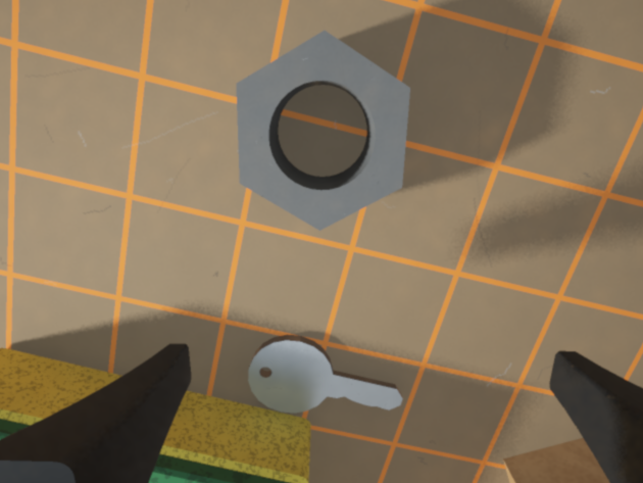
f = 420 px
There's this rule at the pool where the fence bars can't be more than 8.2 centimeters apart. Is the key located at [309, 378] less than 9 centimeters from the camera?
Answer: No
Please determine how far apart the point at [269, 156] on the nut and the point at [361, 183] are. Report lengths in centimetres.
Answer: 2
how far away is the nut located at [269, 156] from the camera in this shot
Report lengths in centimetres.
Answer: 10
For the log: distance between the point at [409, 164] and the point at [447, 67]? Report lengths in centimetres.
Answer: 3
